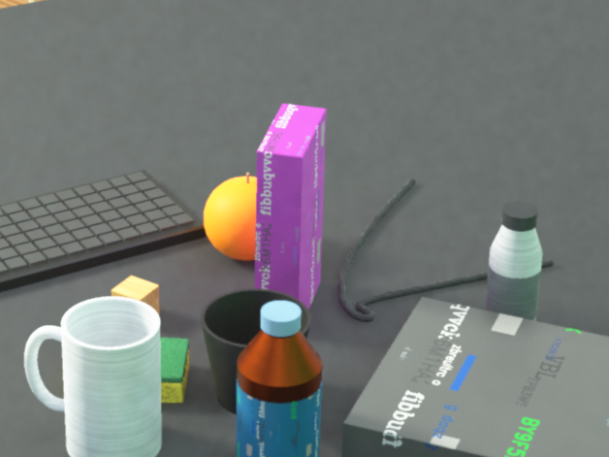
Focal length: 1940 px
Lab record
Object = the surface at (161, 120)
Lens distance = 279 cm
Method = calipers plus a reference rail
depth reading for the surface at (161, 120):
279 cm.
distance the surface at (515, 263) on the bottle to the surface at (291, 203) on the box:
27 cm.
